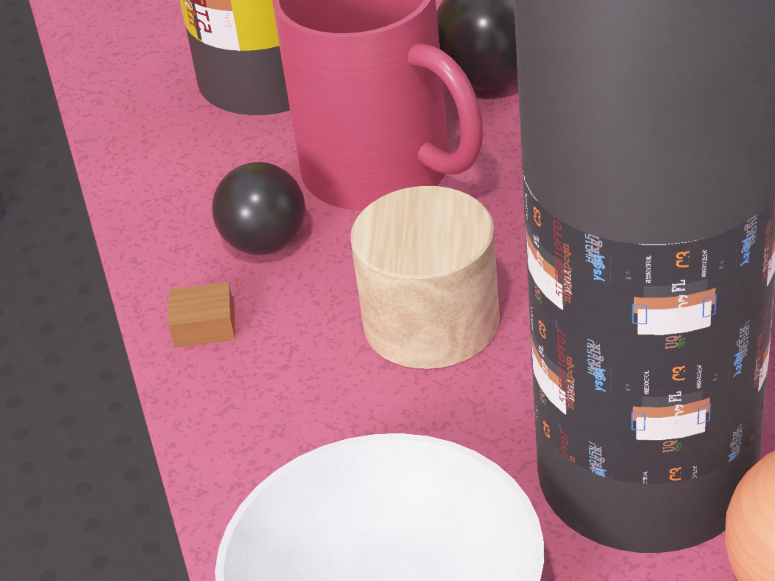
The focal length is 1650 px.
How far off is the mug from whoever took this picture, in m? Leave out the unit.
0.746
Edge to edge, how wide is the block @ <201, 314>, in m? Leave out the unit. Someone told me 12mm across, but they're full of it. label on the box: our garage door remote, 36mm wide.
0.028
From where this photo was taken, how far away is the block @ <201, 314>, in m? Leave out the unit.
0.721
